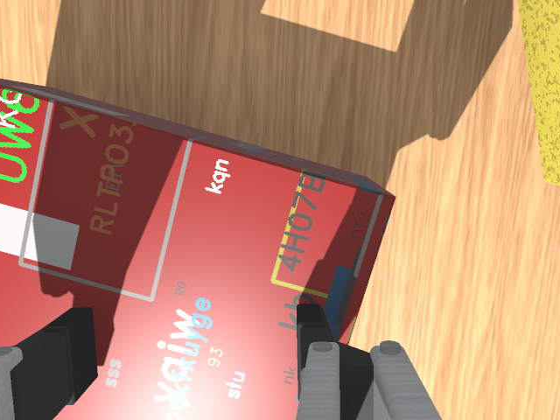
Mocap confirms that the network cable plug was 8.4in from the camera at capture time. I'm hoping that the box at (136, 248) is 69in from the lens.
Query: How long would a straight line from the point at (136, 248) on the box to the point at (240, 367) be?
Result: ~1.9in
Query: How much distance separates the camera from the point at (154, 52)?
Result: ~7.4in
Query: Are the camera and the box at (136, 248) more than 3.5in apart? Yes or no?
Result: yes
